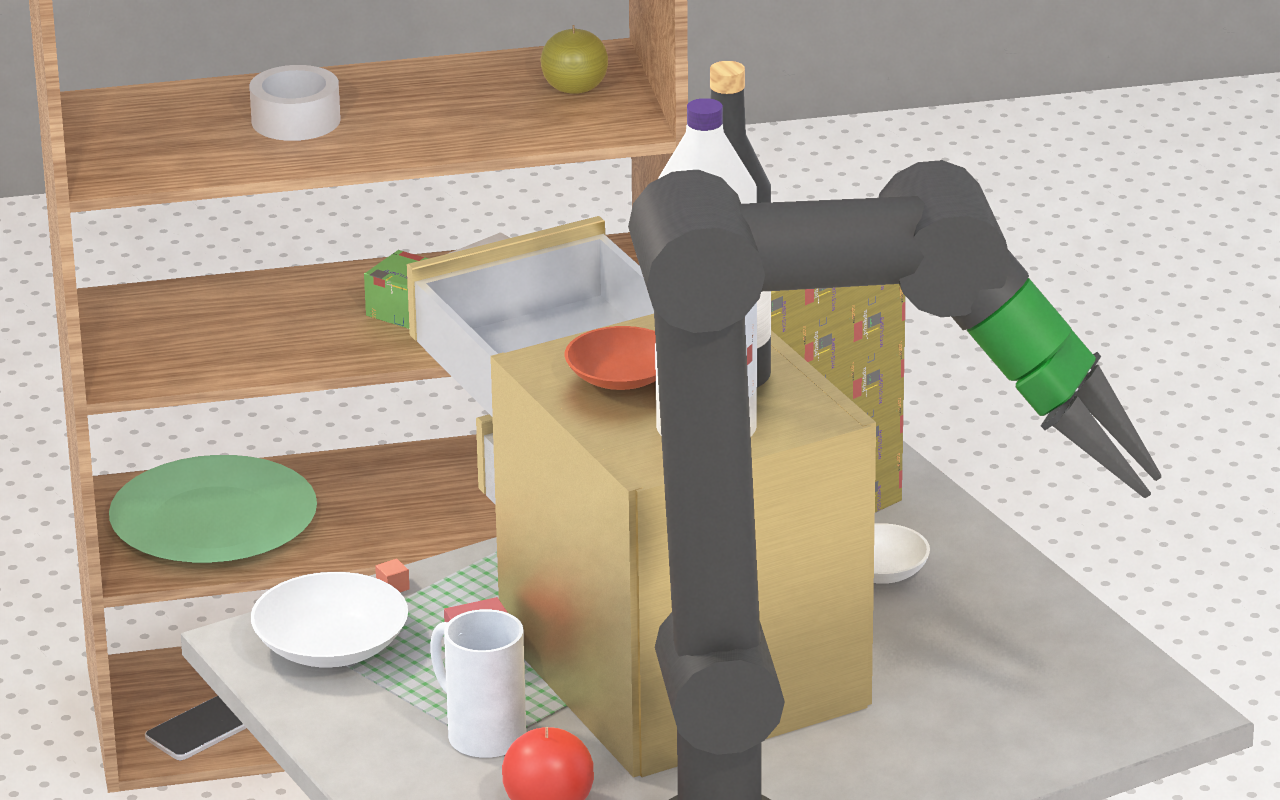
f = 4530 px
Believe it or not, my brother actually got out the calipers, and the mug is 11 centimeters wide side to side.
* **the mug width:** 11 centimeters
